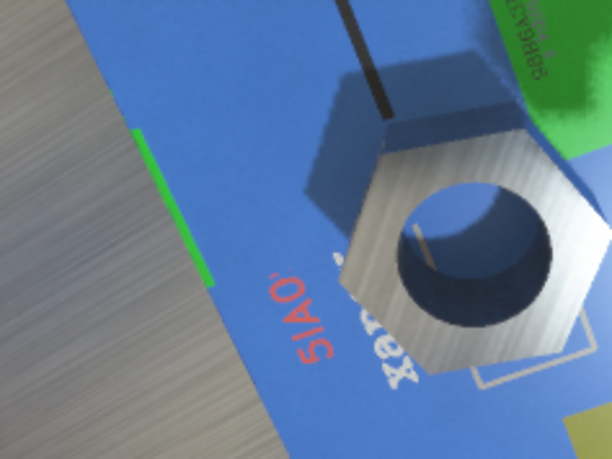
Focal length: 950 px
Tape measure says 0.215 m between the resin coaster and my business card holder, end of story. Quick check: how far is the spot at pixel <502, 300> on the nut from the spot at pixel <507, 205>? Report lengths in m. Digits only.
0.018
